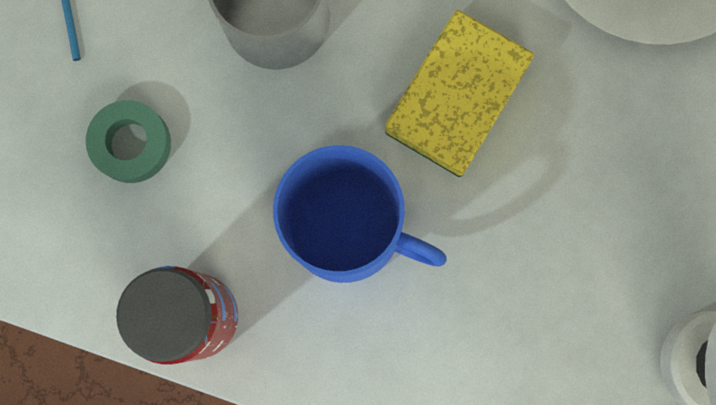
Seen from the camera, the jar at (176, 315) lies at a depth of 63 centimetres.
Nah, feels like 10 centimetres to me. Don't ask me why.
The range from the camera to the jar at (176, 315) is 63 centimetres.
